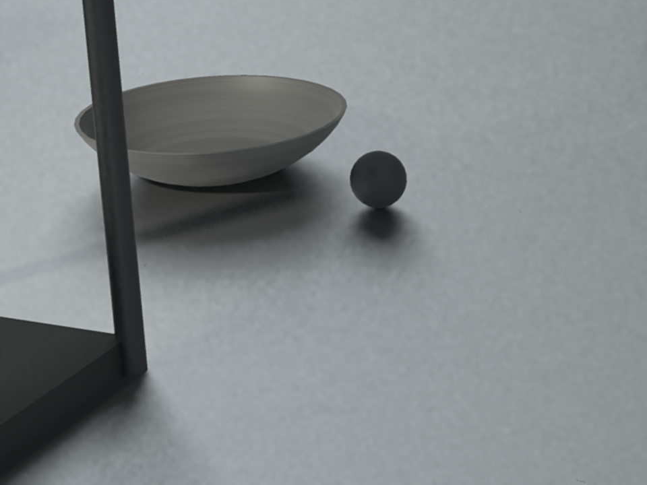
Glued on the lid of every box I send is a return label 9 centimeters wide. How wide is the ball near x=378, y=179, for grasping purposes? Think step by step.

Depth ≈ 120.2 cm
Edge pixels: (350, 179), (406, 179)
Apparent size = 406 - 350 = 56 px
Focal length ≈ 2100 px
Real size = depth * apparent size / focal length = 120.2 * 56 / 2100 = 3.2 cm
